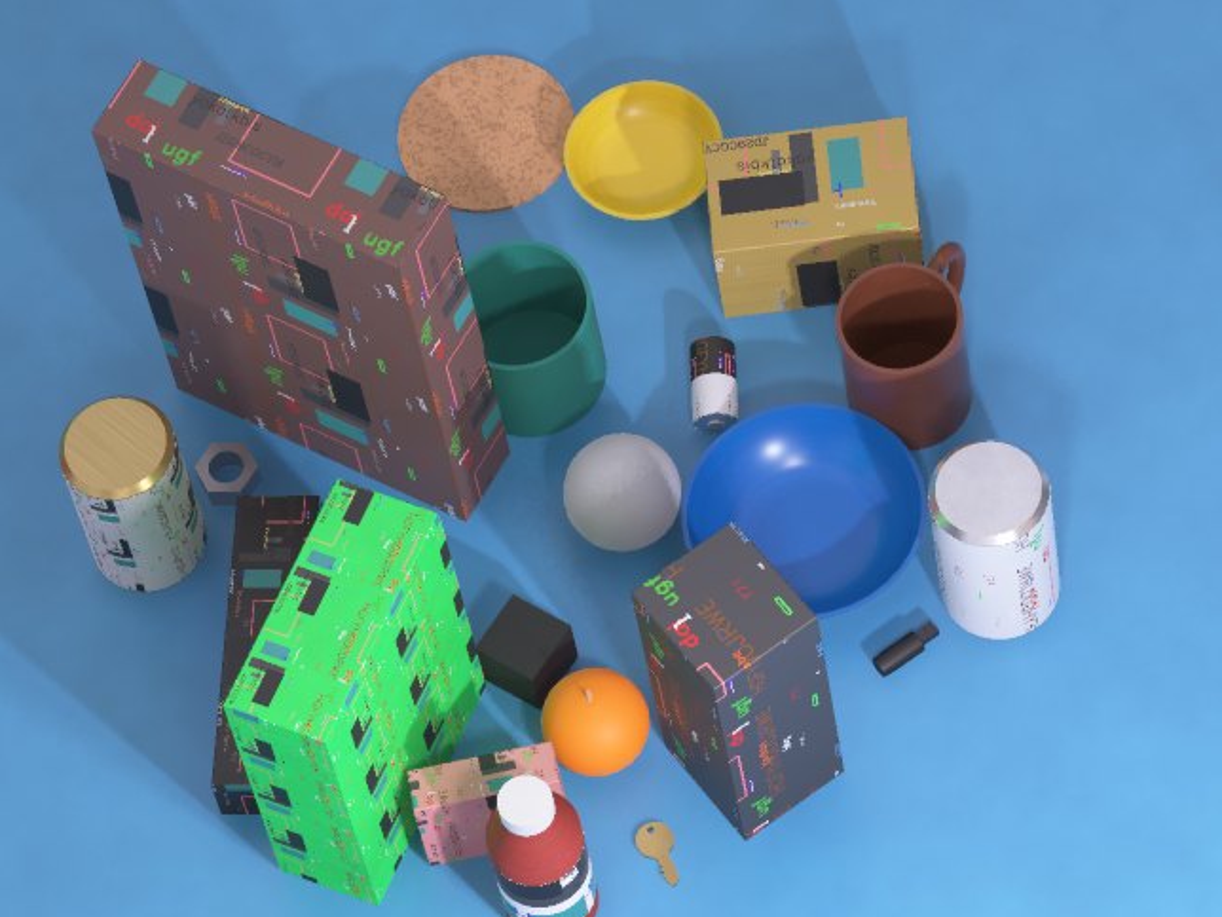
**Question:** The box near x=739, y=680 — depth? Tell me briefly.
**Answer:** Somewhere near 3.69 m.

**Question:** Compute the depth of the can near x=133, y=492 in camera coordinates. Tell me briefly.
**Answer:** Estimated at 3.87 m.

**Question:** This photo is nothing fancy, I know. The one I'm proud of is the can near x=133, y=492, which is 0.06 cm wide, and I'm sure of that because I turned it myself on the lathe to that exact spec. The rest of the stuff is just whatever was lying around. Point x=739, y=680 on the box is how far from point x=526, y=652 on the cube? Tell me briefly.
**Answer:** approx 0.22 m

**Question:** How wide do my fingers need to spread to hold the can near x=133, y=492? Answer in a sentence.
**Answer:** Roughly 0.06 m. The 0.06 cm figure must have the wrong number or unit.

